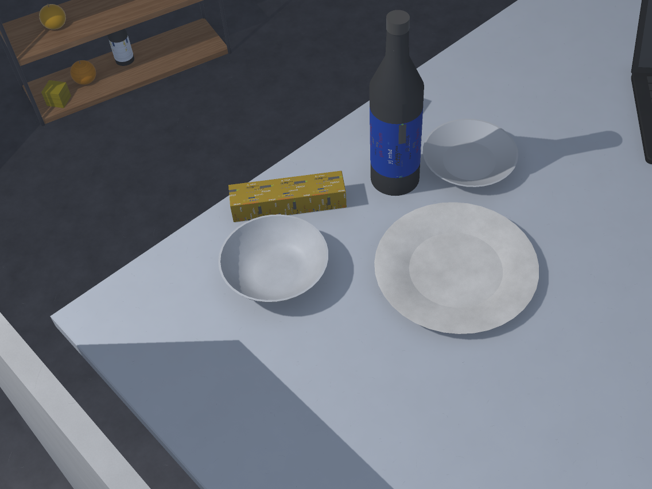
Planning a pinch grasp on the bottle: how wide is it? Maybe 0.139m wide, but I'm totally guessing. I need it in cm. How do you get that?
Distance from the camera ~ 117.6 cm
Opposite edges: (369, 102), (423, 102)
Size in the image = 423 - 369 = 54 px
Focal length ~ 850 px
Physical size = distance from the camera * size in the image / focal length = 117.6 * 54 / 850 = 7.5 cm
